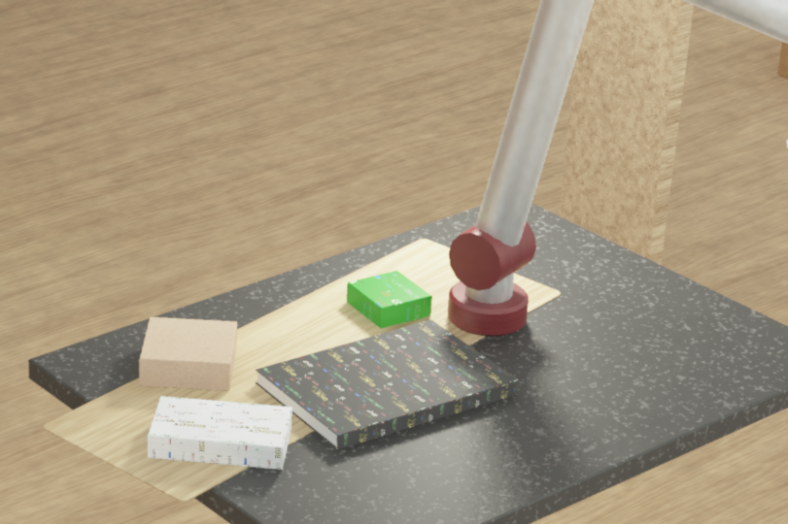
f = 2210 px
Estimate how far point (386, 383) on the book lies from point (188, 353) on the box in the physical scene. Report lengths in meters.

0.22m

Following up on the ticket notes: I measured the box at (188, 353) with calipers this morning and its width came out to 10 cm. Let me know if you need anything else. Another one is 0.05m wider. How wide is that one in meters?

0.15m

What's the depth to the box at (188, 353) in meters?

2.37m

